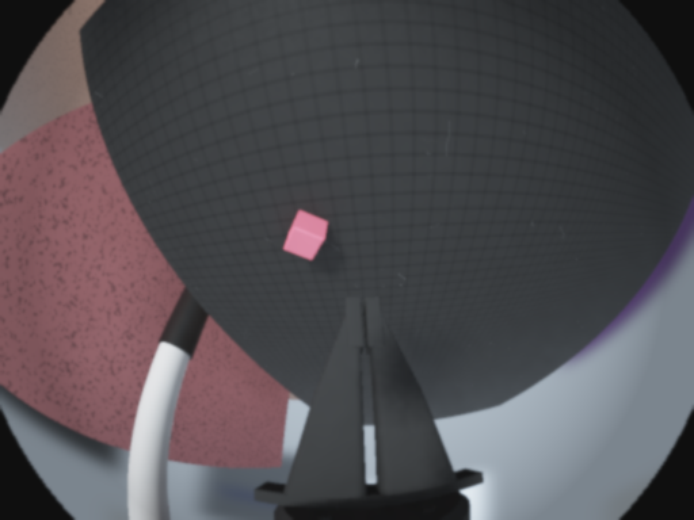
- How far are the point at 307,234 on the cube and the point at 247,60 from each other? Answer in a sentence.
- I'd say 13 centimetres.
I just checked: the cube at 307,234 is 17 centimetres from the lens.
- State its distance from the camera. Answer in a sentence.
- No need to estimate: it's 17 centimetres.
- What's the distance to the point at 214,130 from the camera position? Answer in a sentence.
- That's 13 centimetres.
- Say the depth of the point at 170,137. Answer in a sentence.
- The camera is 13 centimetres from the point at 170,137.
